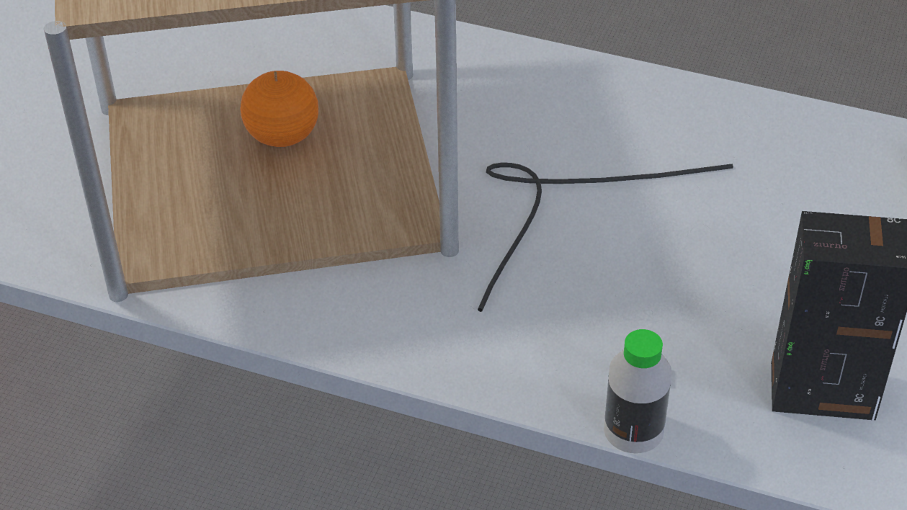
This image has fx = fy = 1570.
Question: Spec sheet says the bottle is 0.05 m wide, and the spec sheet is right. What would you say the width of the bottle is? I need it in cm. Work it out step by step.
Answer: Physical span: about 5.0 cm (as stated)
There's nothing to calculate: the width is 5.0 cm.
